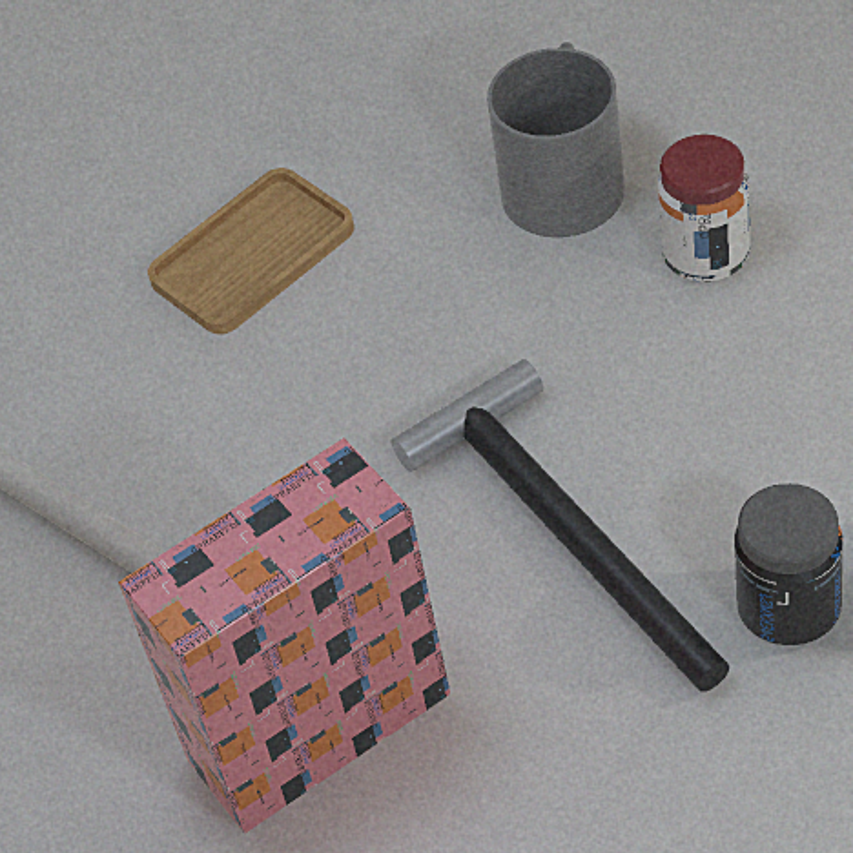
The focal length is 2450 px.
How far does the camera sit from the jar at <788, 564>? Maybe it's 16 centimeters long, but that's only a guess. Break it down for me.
True size ≈ 10.5 cm
Edges: (789, 483), (789, 644)
Apparent size = 644 - 483 = 161 px
Distance from the camera = focal length × true size / apparent size = 2450 × 10.5 / 161 = 159.8 cm
